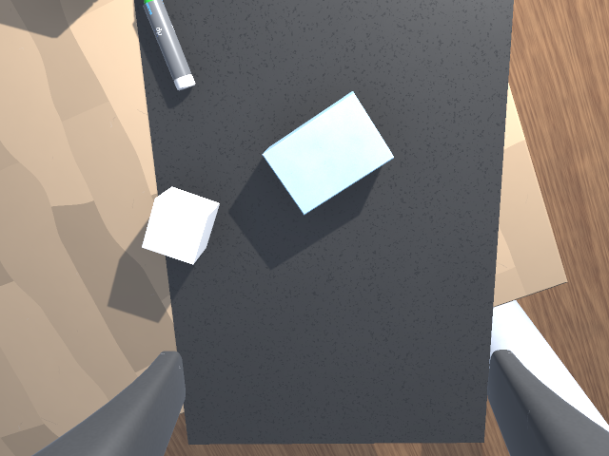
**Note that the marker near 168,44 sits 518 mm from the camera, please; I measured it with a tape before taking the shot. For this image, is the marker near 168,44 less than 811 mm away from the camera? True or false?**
True.

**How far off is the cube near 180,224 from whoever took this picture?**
533 mm.

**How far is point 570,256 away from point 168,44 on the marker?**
1221 mm.

